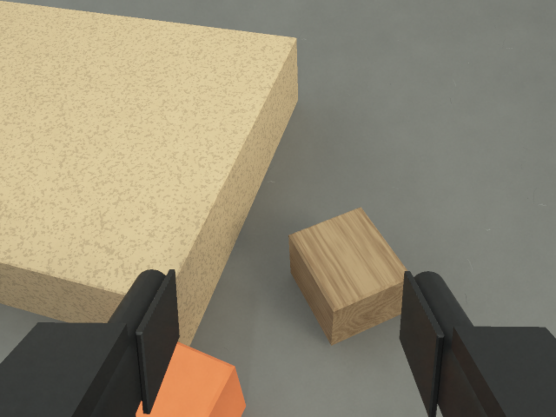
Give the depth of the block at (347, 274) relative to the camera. 23.7cm.
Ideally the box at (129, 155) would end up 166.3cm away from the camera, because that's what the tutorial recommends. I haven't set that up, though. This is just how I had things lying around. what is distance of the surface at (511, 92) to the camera 37.1cm.
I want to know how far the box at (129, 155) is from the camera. 27.4cm.
